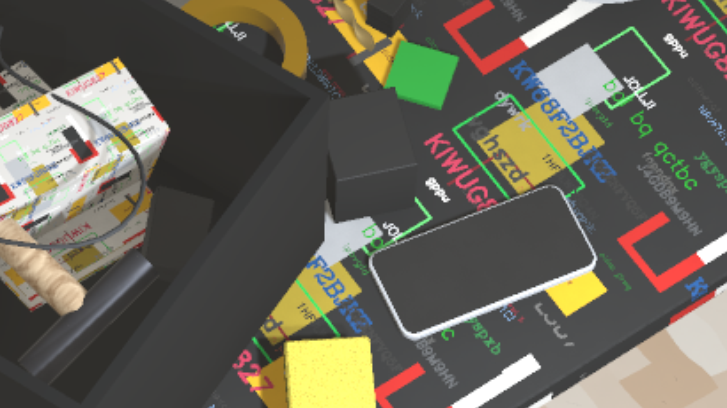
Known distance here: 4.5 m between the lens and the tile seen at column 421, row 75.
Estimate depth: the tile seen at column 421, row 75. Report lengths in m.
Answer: 4.5 m
